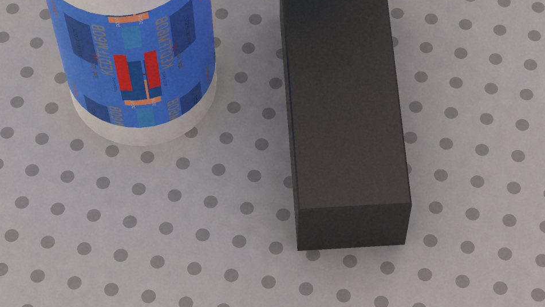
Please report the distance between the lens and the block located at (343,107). 0.527m.
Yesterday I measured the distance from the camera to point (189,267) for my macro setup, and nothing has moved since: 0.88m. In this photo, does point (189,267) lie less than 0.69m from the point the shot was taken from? No.
